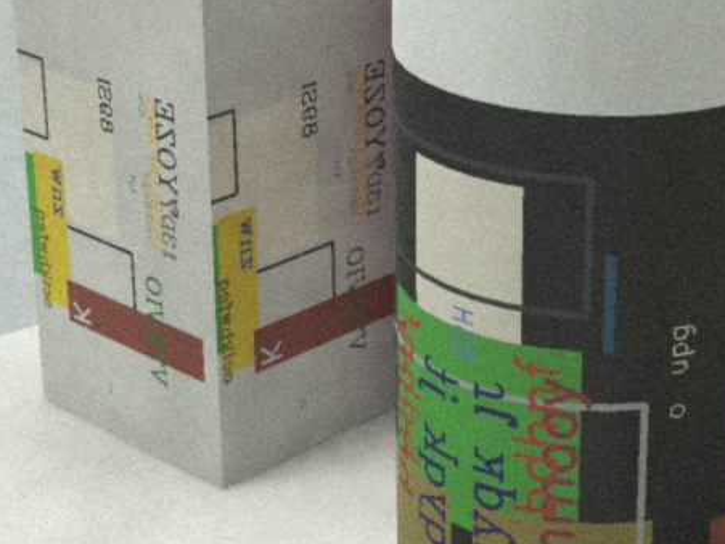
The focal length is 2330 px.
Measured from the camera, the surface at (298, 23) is 55.5 centimetres away.
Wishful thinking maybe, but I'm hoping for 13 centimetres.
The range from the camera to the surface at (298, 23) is 55.5 centimetres.
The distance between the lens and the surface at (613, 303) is 40.6 centimetres.
